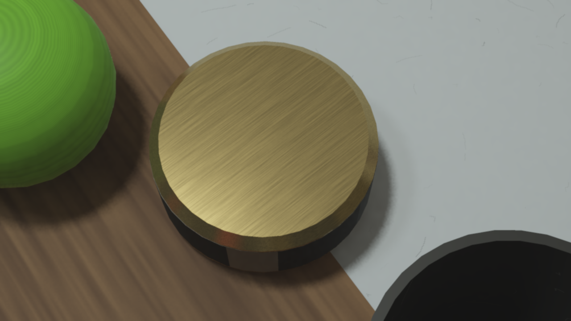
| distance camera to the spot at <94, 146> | 0.34m |
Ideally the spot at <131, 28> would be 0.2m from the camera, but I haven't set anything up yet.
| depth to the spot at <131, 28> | 0.39m |
